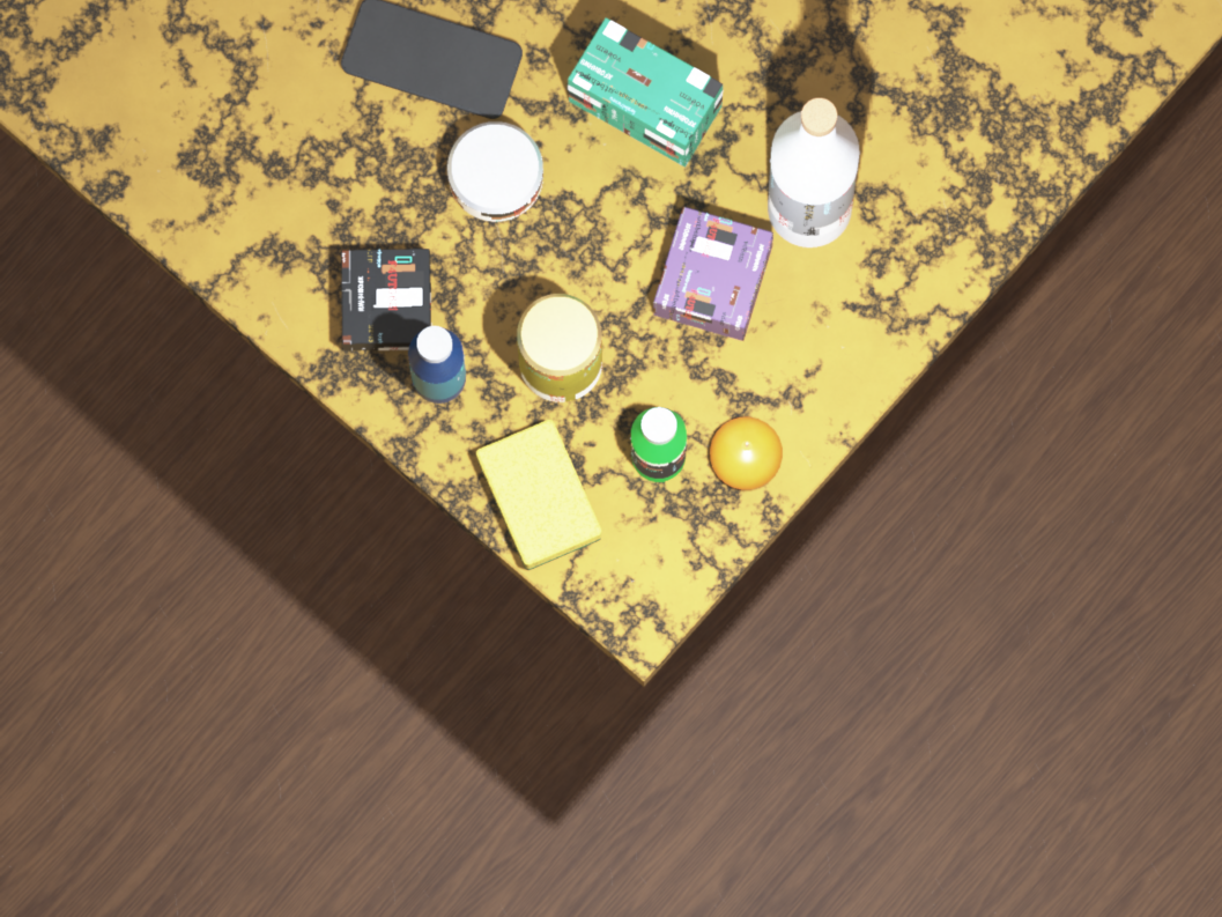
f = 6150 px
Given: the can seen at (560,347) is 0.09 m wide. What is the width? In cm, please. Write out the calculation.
Actual span = 9.0 cm, as given
So the width is 9.0 cm.
